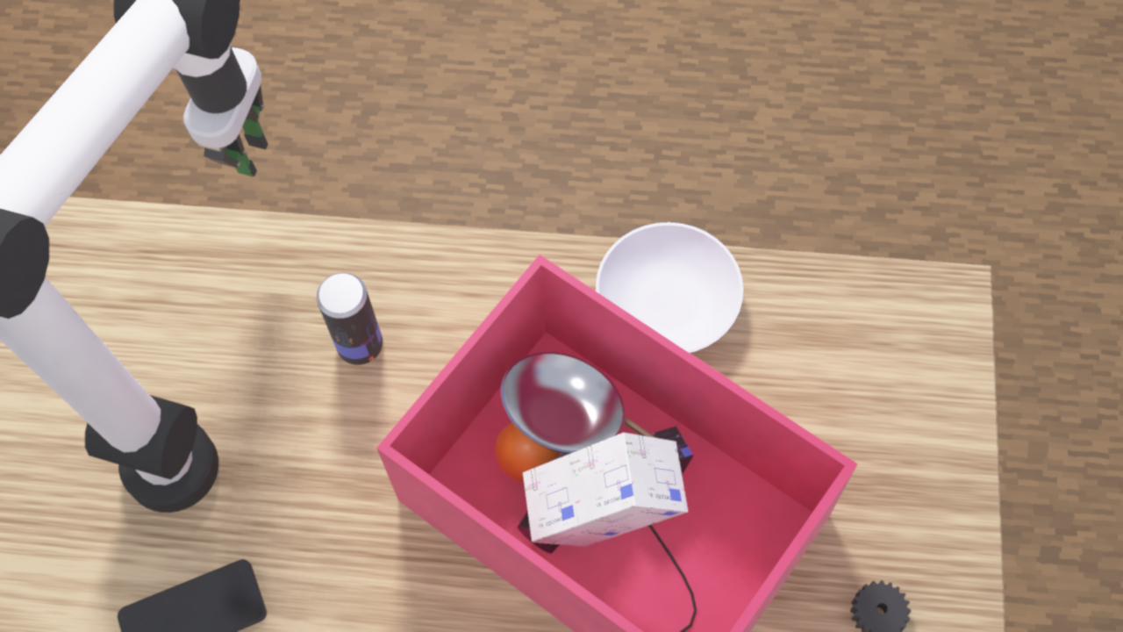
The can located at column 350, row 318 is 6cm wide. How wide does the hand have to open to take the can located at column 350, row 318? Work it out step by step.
Physical size ~ 6.0 cm (from the question)
Answer: 6.0 cm
